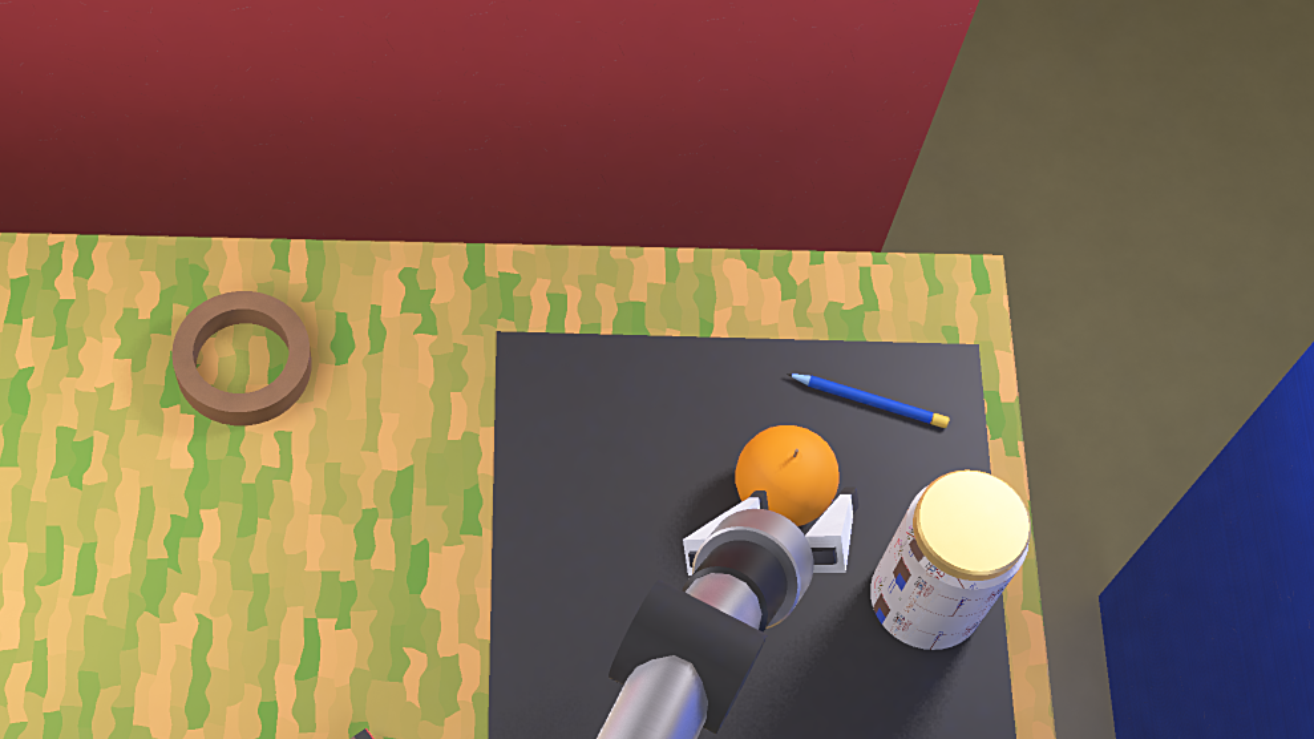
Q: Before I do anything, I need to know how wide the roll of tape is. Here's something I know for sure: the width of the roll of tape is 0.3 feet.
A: 0.3 feet
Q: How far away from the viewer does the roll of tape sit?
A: 4.4 feet
